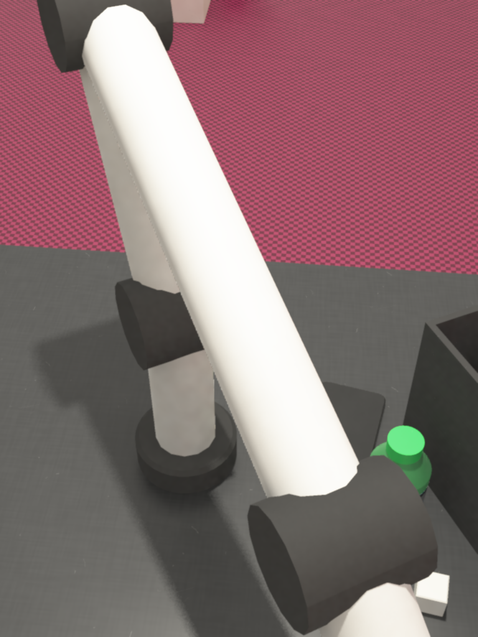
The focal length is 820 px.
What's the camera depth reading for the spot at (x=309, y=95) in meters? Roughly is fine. 2.99 meters, roughly.
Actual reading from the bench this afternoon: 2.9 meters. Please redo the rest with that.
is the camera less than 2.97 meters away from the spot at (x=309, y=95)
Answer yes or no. Yes
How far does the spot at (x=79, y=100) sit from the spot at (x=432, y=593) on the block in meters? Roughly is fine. I get 2.54 meters.
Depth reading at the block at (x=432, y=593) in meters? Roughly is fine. Depth: 0.65 meters.
